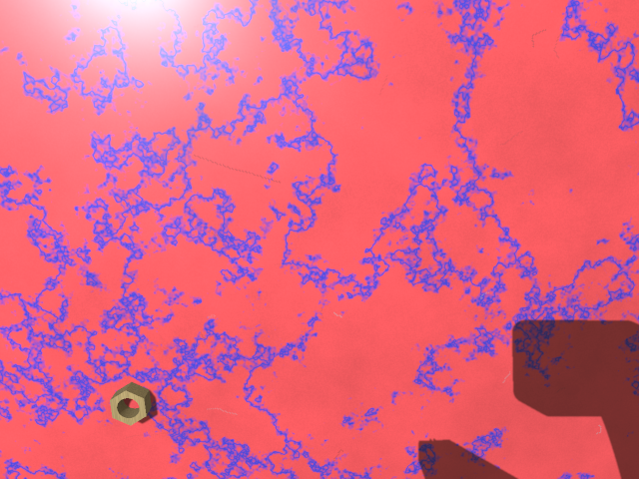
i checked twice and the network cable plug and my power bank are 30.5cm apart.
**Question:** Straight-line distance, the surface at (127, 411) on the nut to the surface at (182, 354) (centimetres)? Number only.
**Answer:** 3.9

